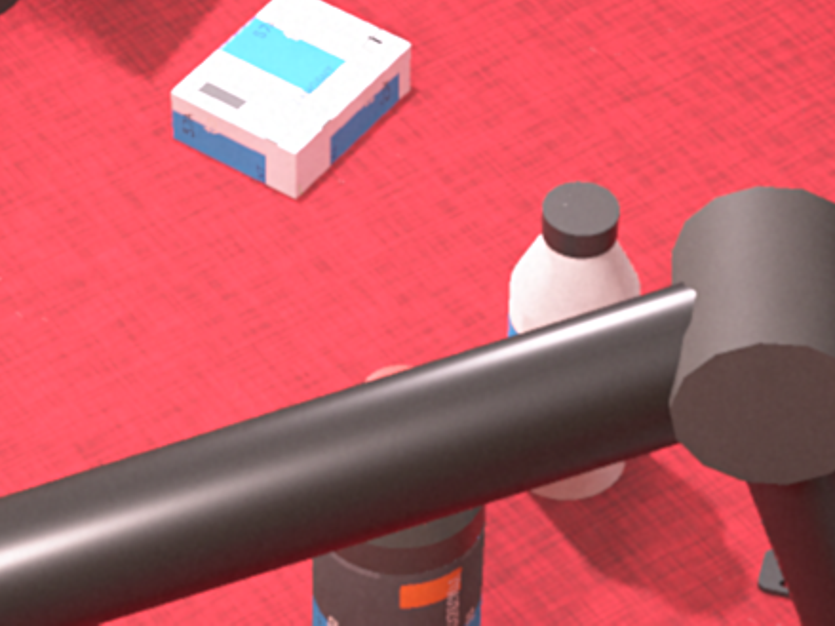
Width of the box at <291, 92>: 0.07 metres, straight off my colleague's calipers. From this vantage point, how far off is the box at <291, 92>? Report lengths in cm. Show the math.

Real span = 7.0 cm, as given
Endpoints: (220, 158), (363, 21)
Apparent span = sqrt((363 - 220)^2 + (158 - 21)^2) = 198 px
Focal length: about 3690 px
Depth = focal length * real span / apparent span = 3690 * 7.0 / 198 = 130.5 cm
